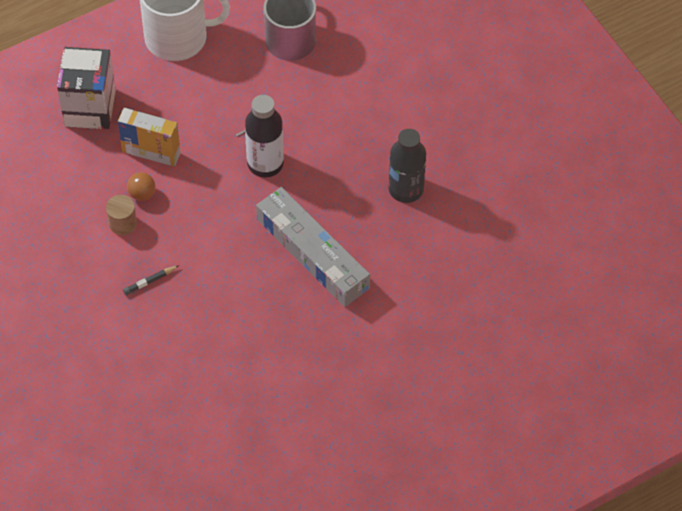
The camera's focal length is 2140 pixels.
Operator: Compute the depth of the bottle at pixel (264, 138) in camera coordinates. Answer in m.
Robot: 2.92m.
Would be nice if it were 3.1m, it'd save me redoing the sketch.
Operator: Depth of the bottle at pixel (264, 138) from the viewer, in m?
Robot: 2.92m.
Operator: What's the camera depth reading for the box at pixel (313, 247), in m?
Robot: 2.9m.
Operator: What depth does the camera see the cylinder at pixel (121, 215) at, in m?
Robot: 2.92m.
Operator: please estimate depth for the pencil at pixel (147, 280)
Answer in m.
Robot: 2.91m.
